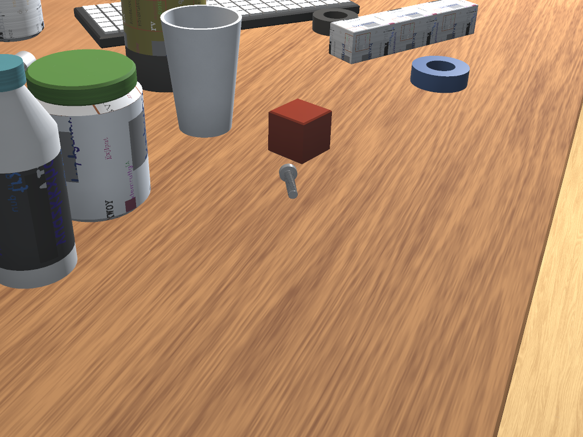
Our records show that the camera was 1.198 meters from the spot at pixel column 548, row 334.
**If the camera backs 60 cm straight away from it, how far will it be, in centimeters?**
179.8 cm

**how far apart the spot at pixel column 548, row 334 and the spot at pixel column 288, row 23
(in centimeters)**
About 68.1 cm

